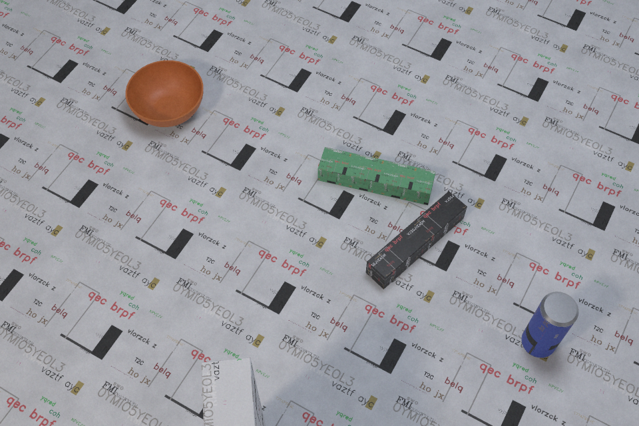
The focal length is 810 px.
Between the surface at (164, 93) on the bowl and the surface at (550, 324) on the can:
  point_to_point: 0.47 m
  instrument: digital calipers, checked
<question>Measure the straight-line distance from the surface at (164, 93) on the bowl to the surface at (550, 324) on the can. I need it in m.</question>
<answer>0.47 m</answer>
